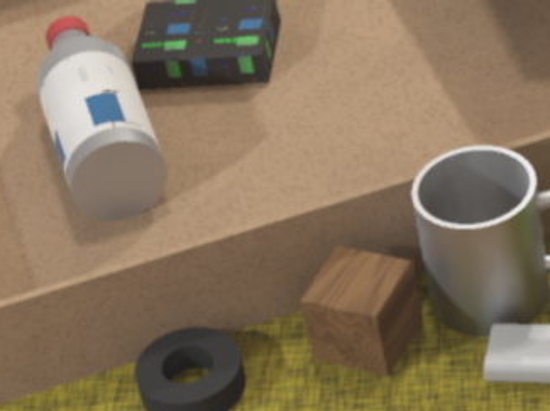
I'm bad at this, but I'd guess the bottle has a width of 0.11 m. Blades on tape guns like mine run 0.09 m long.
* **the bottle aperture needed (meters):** 0.06
